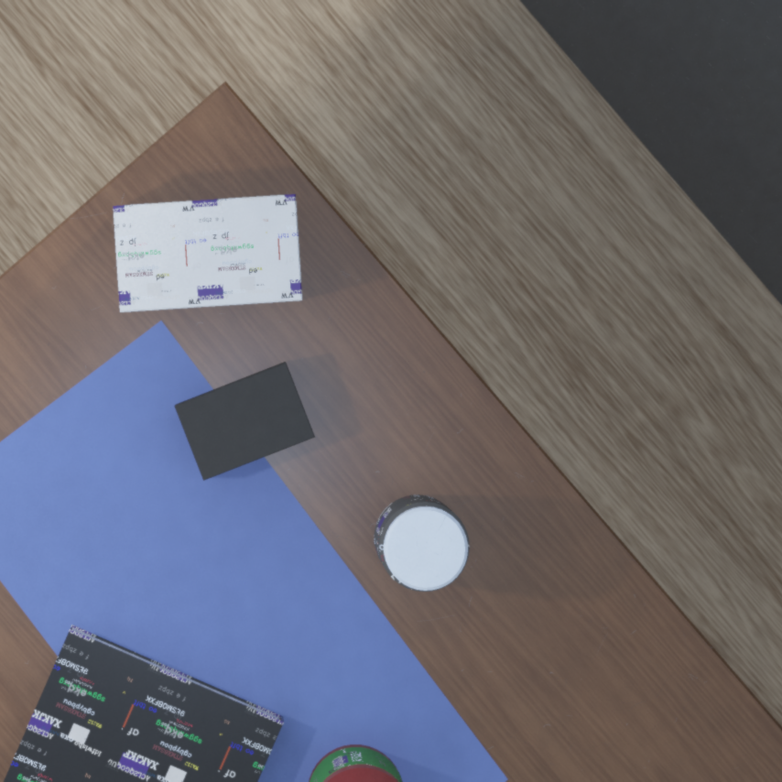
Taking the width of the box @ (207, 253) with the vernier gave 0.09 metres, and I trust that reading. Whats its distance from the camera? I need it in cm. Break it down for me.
Real size = 9.0 cm (given)
Opposite edges: (204, 200), (211, 306)
Size in the image = √((211 - 204)² + (306 - 200)²) = 106 px
Focal length ≈ 3250 px
Distance = focal length × real size / size in the image = 3250 × 9.0 / 106 = 275.9 cm
